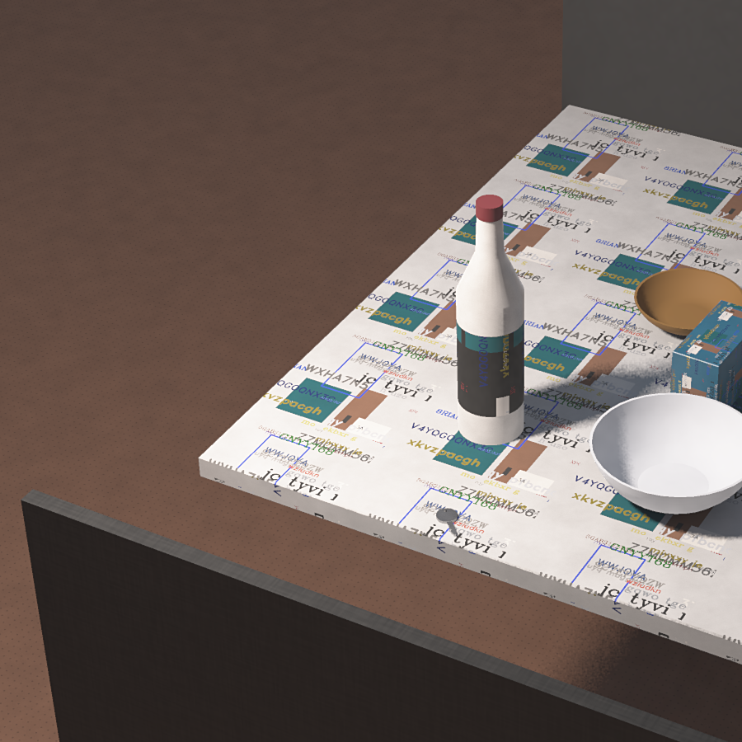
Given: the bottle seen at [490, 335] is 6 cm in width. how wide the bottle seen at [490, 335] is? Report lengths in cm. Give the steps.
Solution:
Actual span ≈ 6.0 cm (given)
There's nothing to calculate: the width is 6.0 cm.
